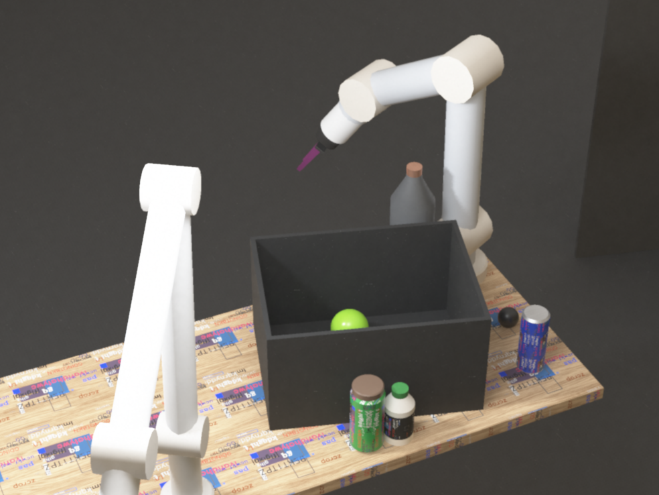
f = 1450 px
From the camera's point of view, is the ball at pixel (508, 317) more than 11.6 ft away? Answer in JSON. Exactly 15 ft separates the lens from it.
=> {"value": true}
